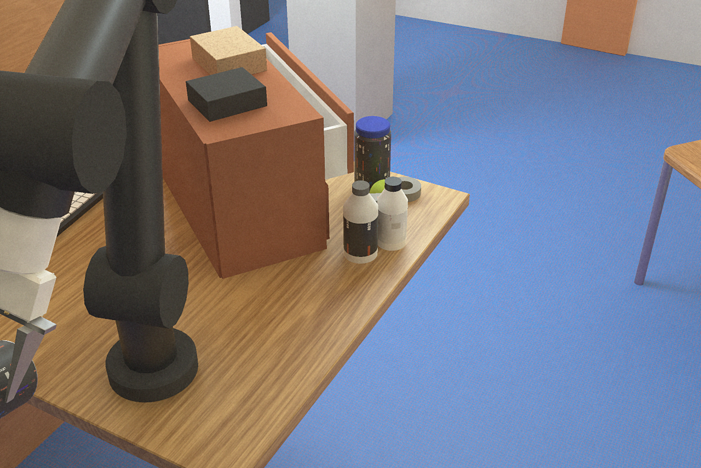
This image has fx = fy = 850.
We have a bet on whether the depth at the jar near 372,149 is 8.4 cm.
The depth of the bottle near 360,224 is 147.5 cm.
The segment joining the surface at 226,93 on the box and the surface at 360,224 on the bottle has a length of 31.7 cm.
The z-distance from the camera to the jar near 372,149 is 164.5 cm.
